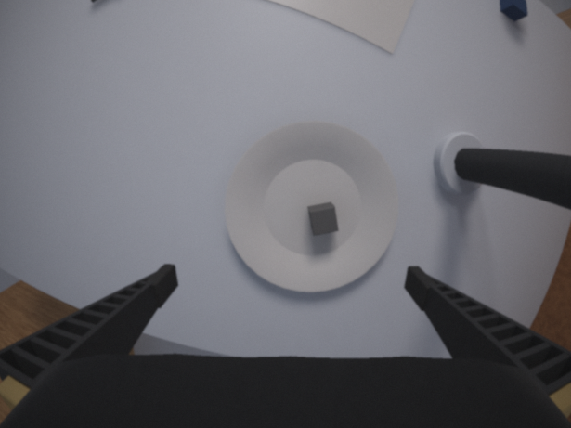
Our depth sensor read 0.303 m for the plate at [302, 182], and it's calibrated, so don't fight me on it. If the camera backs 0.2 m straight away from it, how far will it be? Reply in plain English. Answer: It works out to 0.503 m.
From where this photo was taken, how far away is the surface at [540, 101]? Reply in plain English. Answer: The camera is 0.271 m from the surface at [540, 101].
